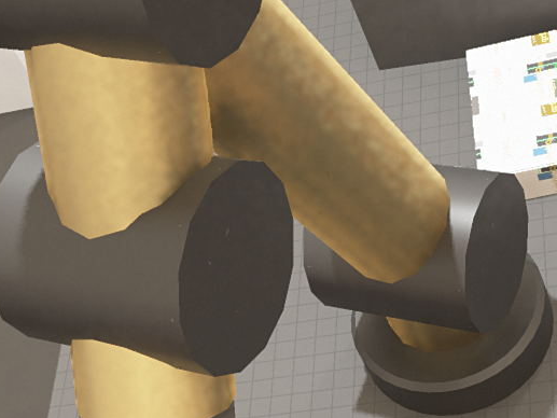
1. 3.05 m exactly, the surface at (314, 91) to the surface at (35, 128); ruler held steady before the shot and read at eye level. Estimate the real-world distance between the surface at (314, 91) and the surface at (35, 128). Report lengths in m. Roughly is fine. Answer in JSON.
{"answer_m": 3.05}
